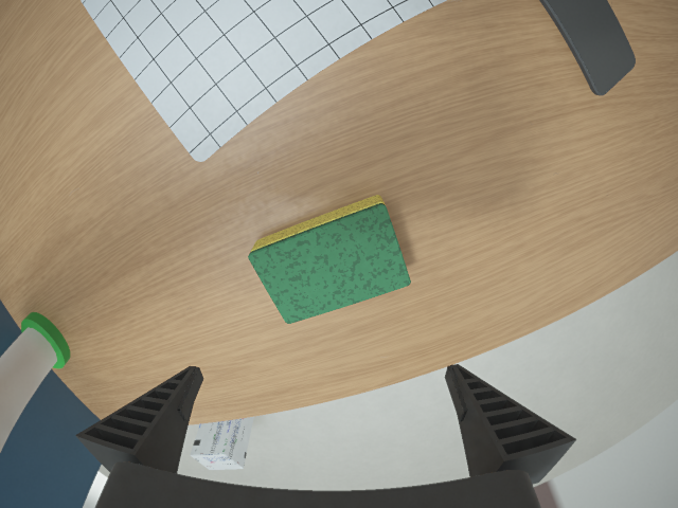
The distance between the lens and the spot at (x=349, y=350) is 30.4 cm.
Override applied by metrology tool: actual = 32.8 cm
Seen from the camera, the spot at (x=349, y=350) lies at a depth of 32.8 cm.
